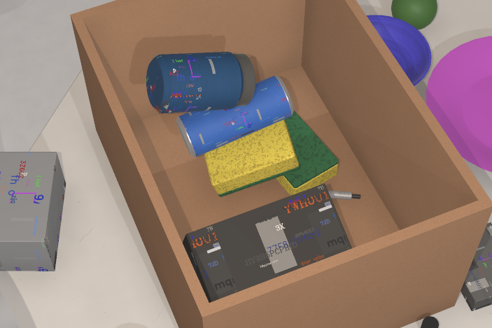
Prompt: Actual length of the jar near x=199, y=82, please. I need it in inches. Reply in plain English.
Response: The longest visible dimension of the jar near x=199, y=82 is 4.8 inches.

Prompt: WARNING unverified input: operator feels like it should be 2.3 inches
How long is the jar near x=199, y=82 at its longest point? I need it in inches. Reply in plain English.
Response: The true length of the jar near x=199, y=82, not its pixel size, is 4.8 inches.

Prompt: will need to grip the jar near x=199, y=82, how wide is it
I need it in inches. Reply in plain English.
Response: In reality, the jar near x=199, y=82 is 2.5 inches wide.

